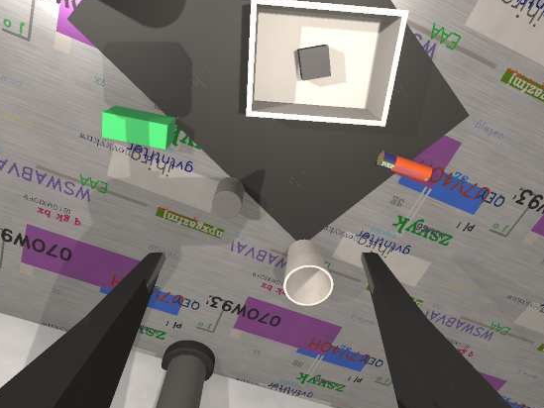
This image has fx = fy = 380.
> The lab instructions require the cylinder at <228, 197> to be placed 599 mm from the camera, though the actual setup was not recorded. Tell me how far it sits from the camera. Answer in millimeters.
475
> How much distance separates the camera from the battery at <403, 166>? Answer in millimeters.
492
